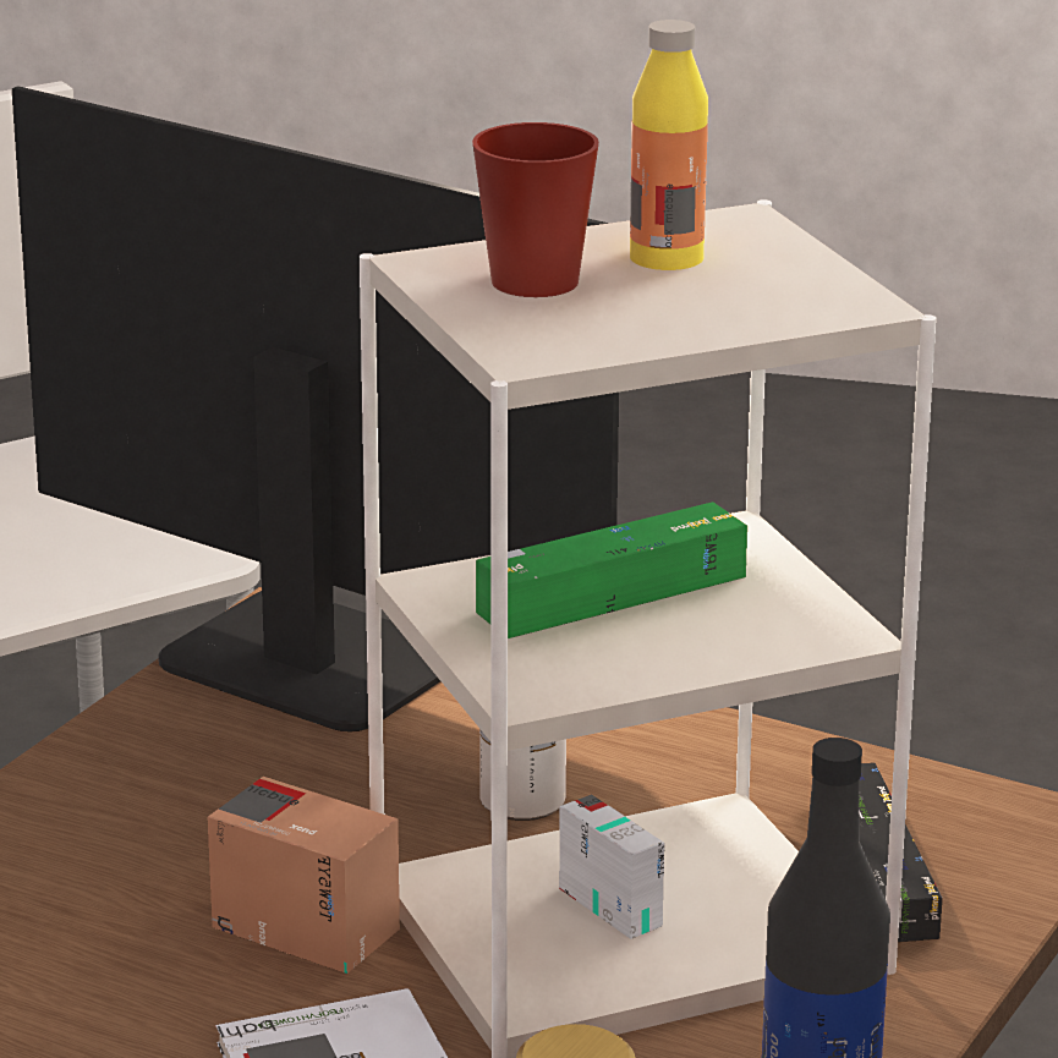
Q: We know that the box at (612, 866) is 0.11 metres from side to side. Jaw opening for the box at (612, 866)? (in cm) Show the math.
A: Physical size ~ 11.0 cm (as stated)
Answer: 11.0 cm
